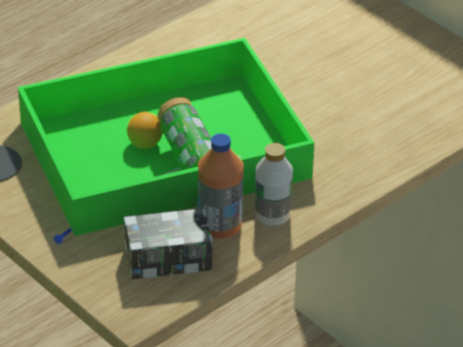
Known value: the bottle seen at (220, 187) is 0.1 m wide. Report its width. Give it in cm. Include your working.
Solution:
Physical size = 10.0 cm (given)
Answer: 10.0 cm
